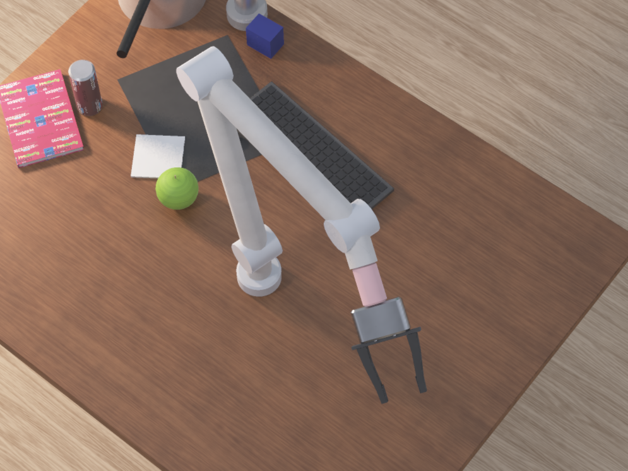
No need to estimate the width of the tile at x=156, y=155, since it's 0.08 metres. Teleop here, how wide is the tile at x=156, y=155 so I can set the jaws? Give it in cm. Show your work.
Physical size = 8.0 cm, as given
Answer: 8.0 cm
